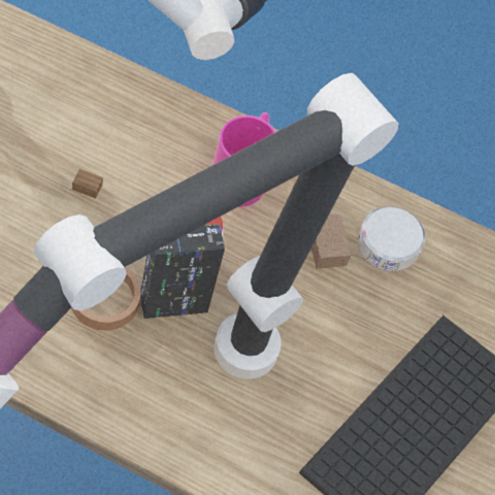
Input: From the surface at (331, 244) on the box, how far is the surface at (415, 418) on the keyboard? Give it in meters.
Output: 0.26 metres.
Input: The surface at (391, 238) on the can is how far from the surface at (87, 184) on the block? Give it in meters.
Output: 0.41 metres.
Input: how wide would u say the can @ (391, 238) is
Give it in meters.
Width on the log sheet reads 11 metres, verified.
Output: It looks closer to 0.08 metres, so I'd double-check that 11 metres.
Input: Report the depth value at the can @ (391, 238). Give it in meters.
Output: 1.91 metres.
